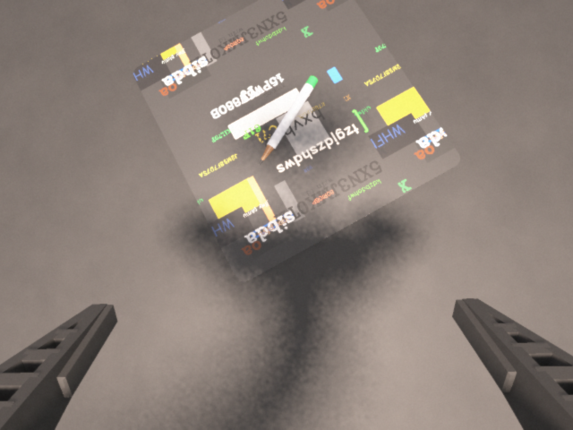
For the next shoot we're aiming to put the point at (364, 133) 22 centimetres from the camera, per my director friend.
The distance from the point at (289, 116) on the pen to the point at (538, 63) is 26.1 centimetres.
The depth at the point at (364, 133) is 36.9 centimetres.
